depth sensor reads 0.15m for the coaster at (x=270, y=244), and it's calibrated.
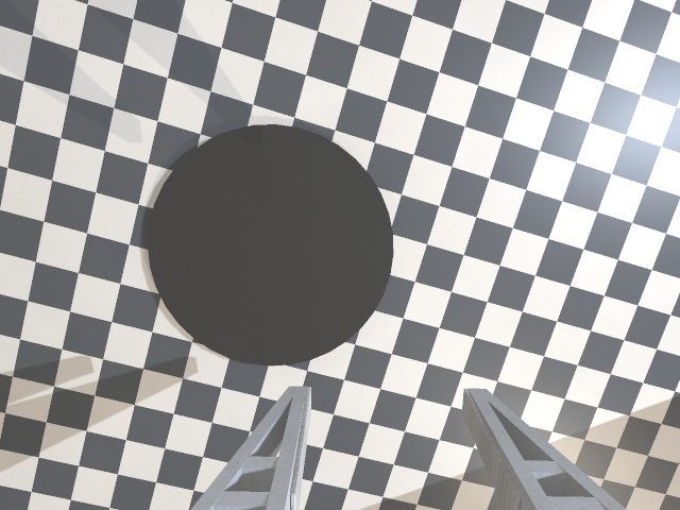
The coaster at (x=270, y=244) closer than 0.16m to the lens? Yep
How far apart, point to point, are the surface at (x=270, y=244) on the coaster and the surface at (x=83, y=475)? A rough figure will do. 0.11m
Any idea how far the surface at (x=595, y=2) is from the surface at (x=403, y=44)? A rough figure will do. 0.07m
